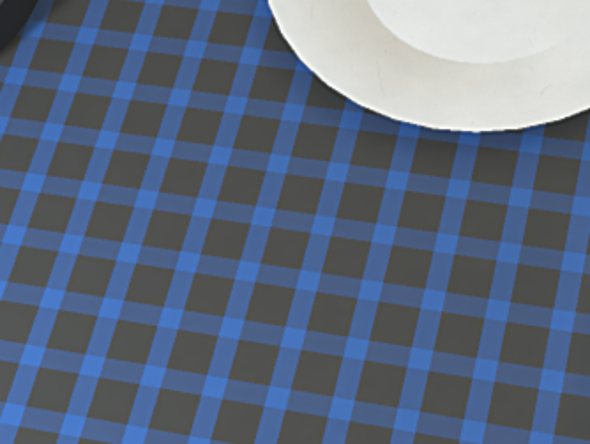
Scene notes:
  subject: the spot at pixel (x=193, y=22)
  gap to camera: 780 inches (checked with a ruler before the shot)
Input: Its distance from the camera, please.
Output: Roughly 32.9 inches. The 780 inches figure must have the wrong number or unit.
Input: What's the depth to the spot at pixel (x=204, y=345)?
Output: 29.5 inches.
